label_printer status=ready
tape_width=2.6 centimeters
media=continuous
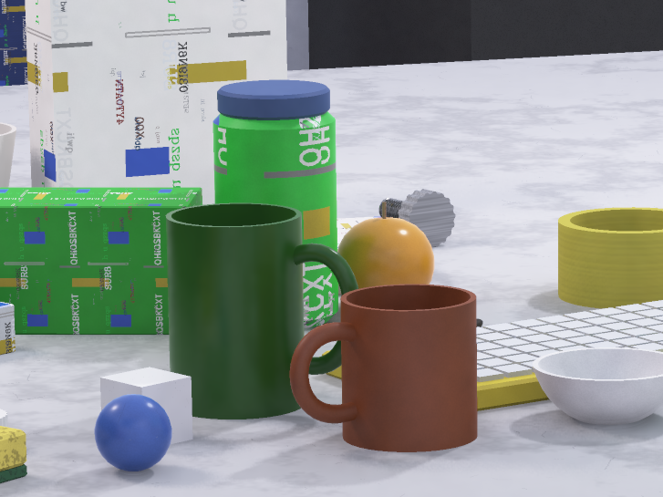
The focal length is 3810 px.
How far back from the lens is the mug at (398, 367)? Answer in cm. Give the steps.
Physical size ≈ 10.0 cm
Edge pixels: (290, 369), (476, 367)
Apparent size = √((476 - 290)² + (369 - 367)²) = 186 px
Distance from the camera = focal length × physical size / apparent size = 3810 × 10.0 / 186 = 204.8 cm
